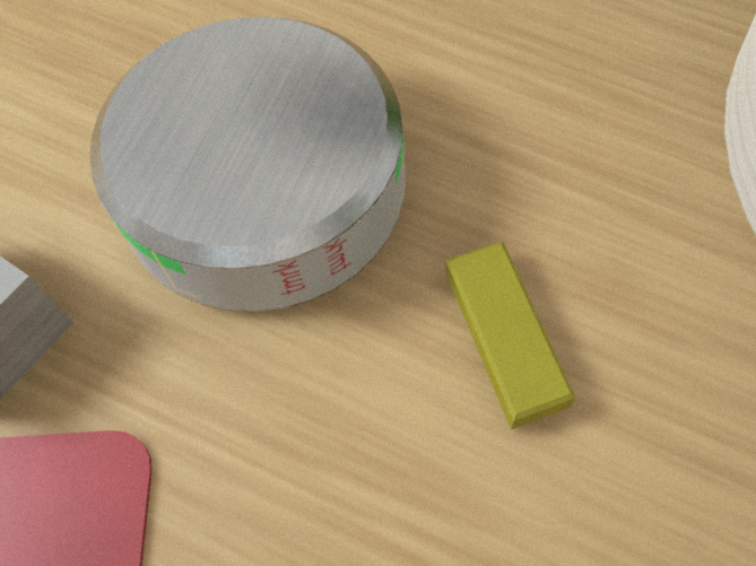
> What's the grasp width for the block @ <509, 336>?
1.8 centimetres
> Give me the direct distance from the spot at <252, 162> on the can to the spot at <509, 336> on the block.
8.2 centimetres
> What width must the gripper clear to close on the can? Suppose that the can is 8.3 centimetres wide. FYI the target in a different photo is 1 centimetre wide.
8.3 centimetres
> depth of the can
21.7 centimetres
